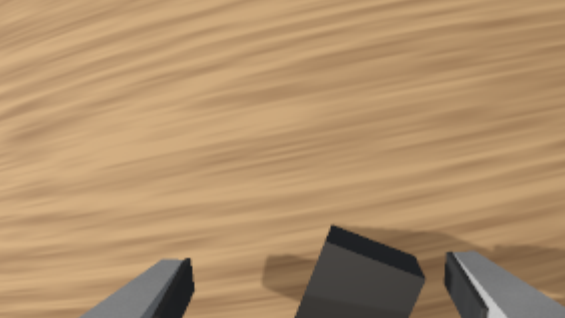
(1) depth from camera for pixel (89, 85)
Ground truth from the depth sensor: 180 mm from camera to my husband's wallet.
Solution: about 163 mm
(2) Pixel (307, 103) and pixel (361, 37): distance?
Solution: about 27 mm
